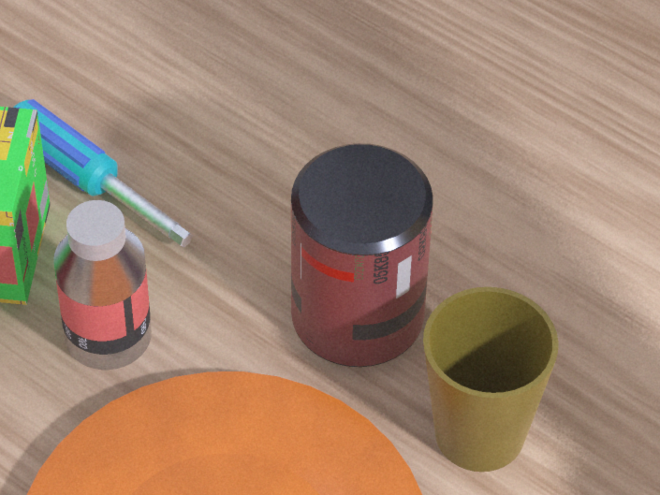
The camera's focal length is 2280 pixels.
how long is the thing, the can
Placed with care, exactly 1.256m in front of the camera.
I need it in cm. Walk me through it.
Distance from the camera: about 125.6 cm, as given
Opposite edges: (362, 143), (362, 366)
Apparent span = 366 - 143 = 223 px
True span = distance from the camera * apparent span / focal length = 125.6 * 223 / 2280 = 12.3 cm
